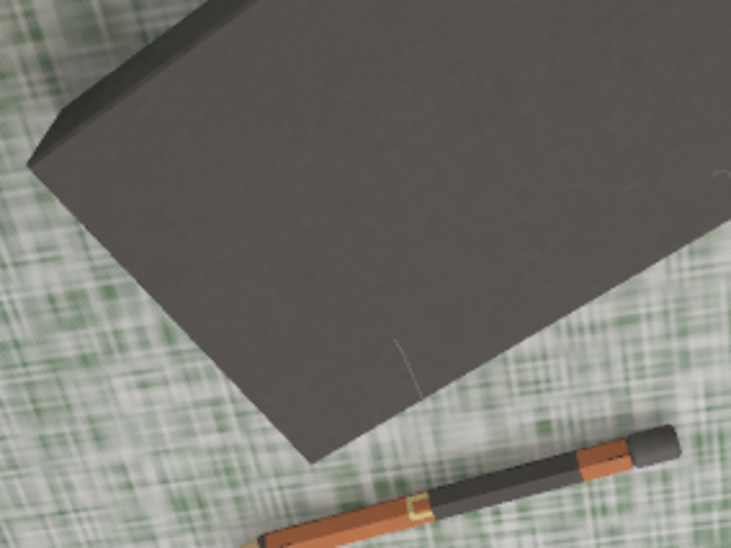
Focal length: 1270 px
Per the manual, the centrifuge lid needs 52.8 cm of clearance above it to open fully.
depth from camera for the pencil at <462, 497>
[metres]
0.276 m

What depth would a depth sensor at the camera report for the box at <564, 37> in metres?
0.203 m

